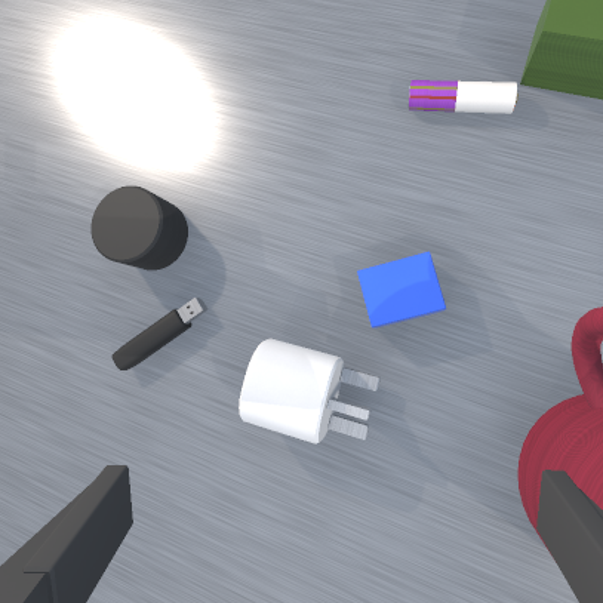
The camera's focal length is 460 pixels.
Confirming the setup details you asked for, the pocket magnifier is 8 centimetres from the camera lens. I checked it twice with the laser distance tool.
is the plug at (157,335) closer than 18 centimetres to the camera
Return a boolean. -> false
